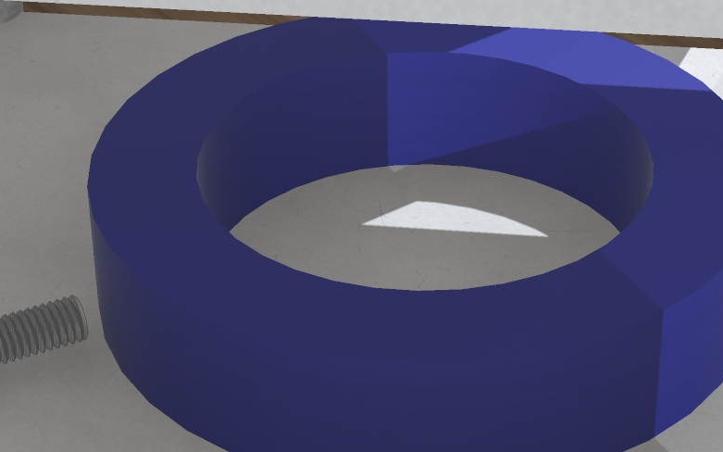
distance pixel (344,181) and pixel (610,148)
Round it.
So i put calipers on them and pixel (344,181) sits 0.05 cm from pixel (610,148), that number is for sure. It looks closer to 0.05 meters, so I'd double-check that 0.05 cm.
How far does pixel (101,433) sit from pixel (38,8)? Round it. about 0.18 meters
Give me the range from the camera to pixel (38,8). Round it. about 0.49 meters
